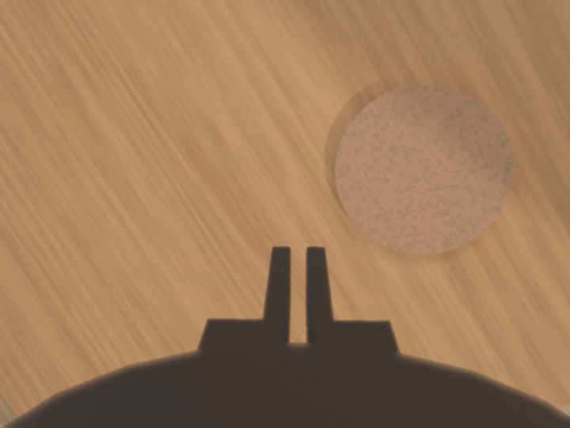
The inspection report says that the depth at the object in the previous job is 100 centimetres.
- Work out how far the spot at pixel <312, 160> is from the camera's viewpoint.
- 27.1 centimetres.
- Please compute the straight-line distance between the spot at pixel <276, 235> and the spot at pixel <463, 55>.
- 14.7 centimetres.
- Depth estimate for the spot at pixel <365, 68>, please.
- 24.8 centimetres.
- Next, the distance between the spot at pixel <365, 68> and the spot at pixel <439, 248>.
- 10.8 centimetres.
